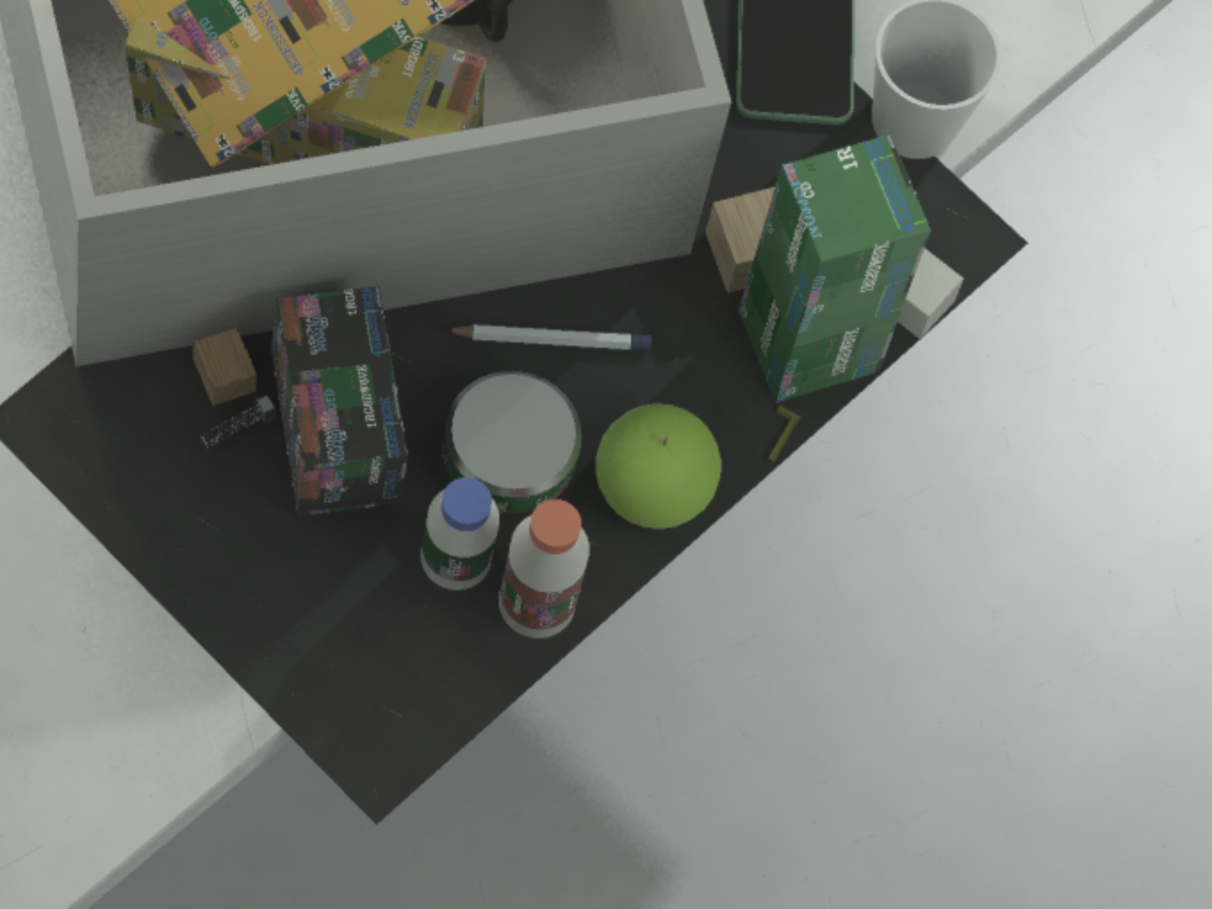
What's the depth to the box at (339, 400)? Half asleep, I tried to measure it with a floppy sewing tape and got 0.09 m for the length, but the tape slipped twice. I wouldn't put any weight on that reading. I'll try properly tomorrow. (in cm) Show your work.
Real size ~ 13.5 cm
Edge pixels: (322, 293), (356, 507)
Size in the image = sqrt((356 - 322)**2 + (507 - 293)**2) = 217 px
Focal length ~ 5200 px
Depth = focal length * real size / size in the image = 5200 * 13.5 / 217 = 323.5 cm
